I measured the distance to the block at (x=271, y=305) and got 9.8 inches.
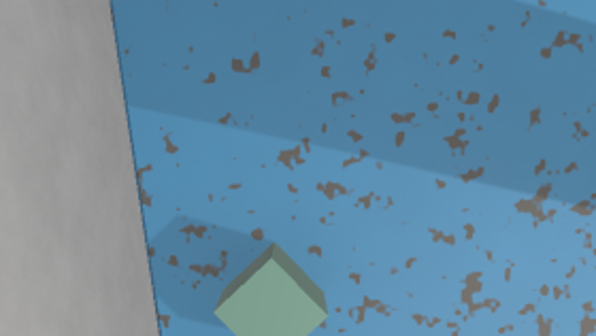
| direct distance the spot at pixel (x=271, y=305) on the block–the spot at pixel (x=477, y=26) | 6.6 inches |
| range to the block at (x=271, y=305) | 9.8 inches |
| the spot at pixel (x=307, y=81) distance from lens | 11 inches |
